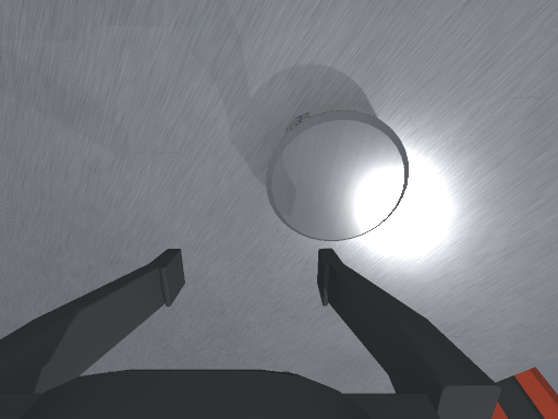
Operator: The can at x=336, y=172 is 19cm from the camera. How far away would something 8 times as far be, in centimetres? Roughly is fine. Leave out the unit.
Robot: 152
